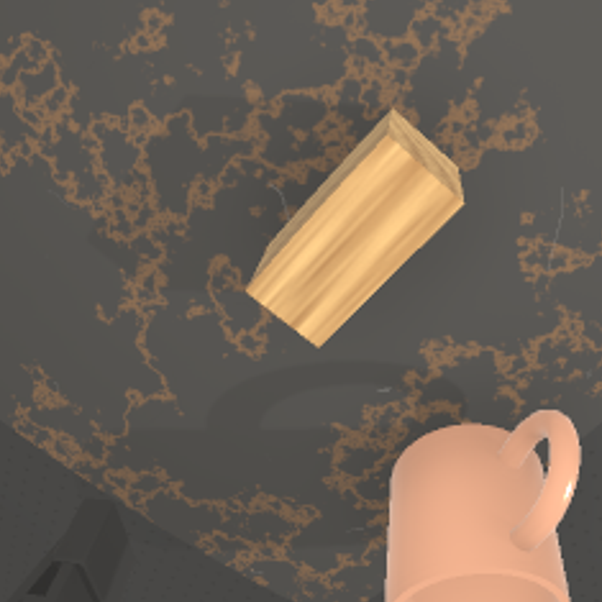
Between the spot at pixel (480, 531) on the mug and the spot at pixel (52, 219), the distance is 192 mm.
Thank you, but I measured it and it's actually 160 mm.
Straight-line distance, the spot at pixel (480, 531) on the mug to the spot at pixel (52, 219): 160 mm.
